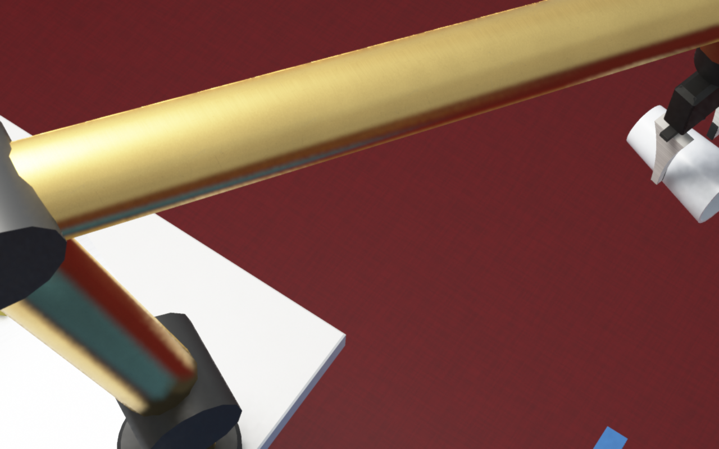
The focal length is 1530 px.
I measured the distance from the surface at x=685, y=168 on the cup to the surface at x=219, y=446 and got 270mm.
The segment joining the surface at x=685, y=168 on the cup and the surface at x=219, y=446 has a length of 270mm.
